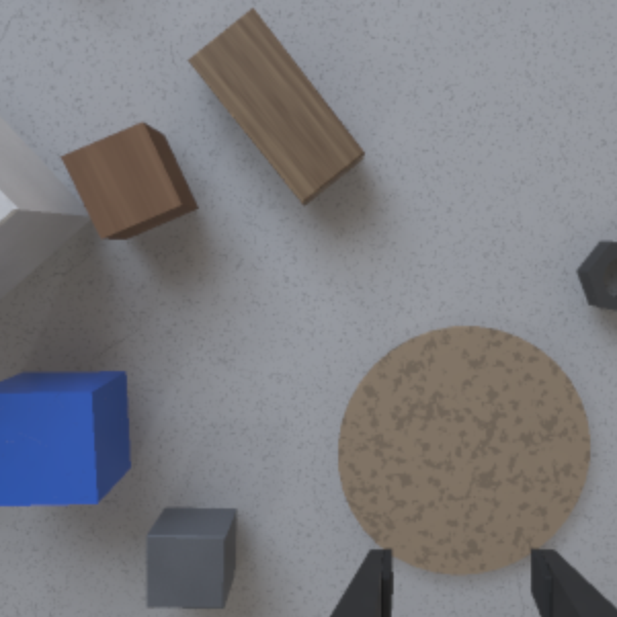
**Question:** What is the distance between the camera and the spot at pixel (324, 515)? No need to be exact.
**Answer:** roughly 29 cm

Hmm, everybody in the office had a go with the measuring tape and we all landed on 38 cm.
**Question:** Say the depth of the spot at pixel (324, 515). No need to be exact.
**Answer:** 38 cm

